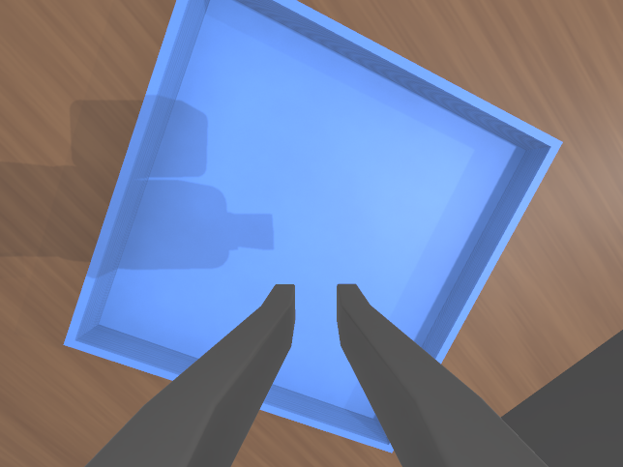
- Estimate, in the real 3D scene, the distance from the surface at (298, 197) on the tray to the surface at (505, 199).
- 15.3 cm
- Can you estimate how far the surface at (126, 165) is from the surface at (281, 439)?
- 24.7 cm
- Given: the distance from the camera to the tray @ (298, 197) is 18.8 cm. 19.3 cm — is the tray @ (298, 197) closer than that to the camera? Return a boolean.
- True
